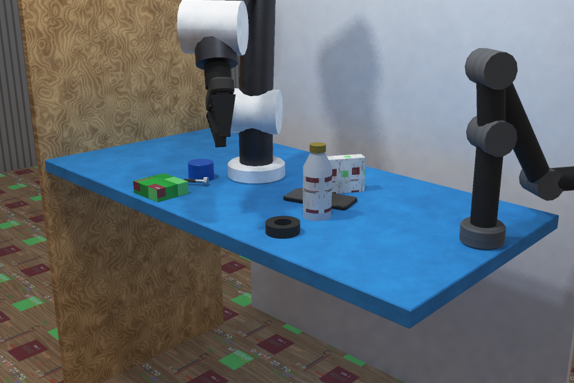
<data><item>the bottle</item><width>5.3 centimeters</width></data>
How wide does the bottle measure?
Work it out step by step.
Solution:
Physical span = 5.3 cm (from the question)
Answer: 5.3 cm
